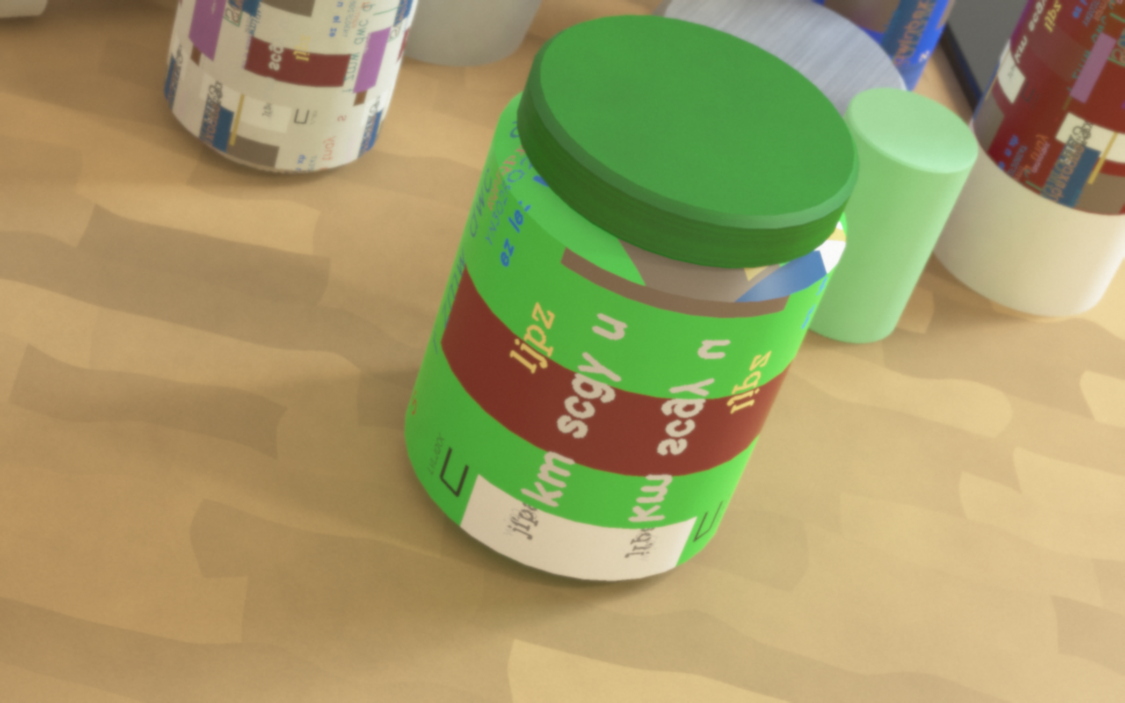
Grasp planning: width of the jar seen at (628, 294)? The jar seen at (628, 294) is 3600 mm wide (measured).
3600 mm can't be right. It looks like about 81 mm.
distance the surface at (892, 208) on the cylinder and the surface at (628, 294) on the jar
It's about 156 mm.
